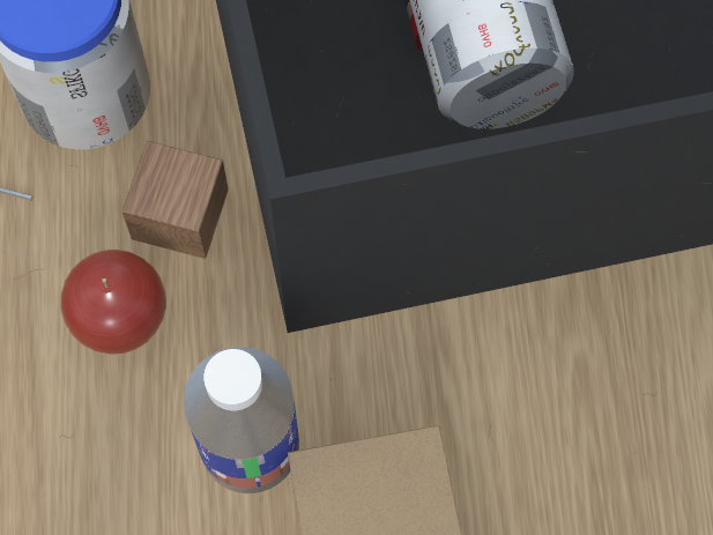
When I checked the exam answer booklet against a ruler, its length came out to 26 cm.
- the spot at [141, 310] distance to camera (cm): 98
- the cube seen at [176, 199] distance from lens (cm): 100.5
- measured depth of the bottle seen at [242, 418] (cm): 88
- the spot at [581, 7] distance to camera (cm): 110.2
